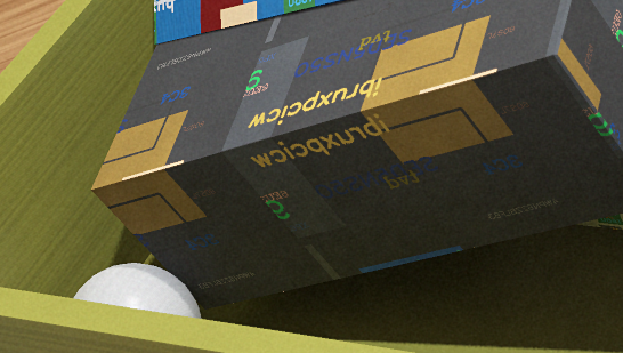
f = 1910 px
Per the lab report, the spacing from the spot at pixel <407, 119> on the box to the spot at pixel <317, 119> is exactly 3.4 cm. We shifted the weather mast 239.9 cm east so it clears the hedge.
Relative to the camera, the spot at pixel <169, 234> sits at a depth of 72.3 cm.
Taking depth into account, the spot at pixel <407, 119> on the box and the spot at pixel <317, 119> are 3.4 cm apart.
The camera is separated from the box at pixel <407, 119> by 63.9 cm.
